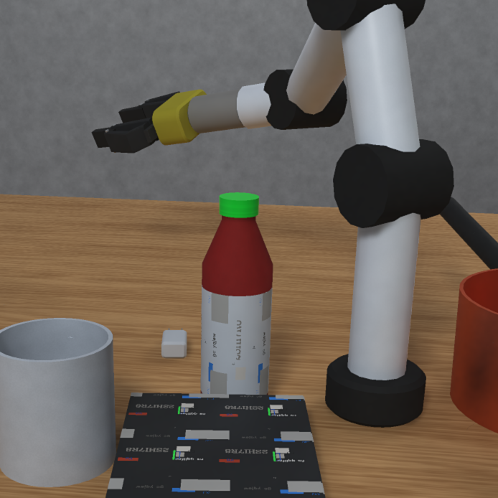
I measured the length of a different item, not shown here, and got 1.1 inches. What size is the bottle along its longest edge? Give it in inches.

6.1 inches

